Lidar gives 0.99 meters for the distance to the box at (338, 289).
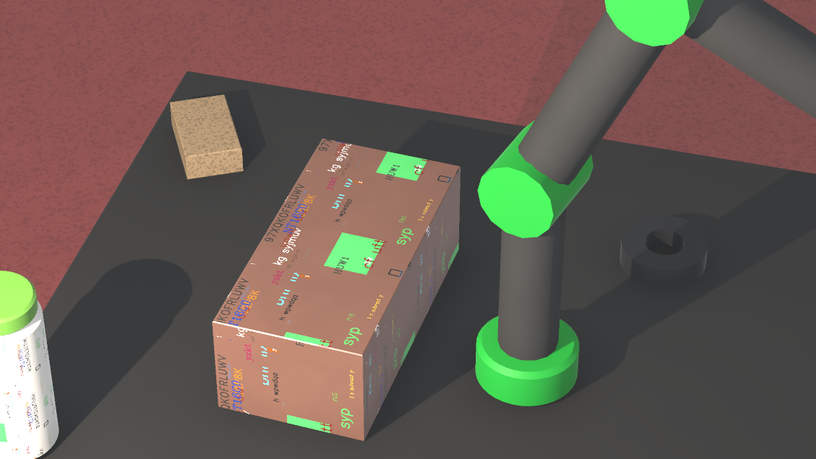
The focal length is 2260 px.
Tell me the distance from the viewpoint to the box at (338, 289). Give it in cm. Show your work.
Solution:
Distance from the camera ≈ 99.0 cm (given)
There's nothing to calculate: the depth is 99.0 cm.
